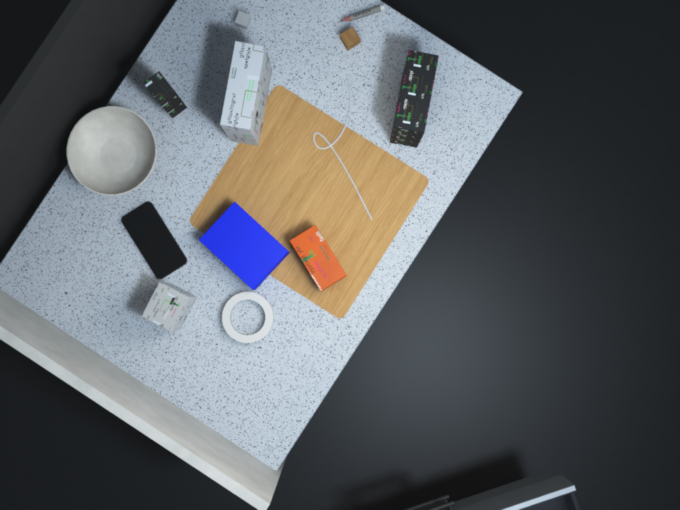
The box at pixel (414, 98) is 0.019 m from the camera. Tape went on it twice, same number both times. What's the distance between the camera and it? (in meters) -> I think there's been a mix-up: it looks like 1.94 m, not 0.019 m.
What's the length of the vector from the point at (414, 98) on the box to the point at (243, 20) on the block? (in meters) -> ~0.44 m
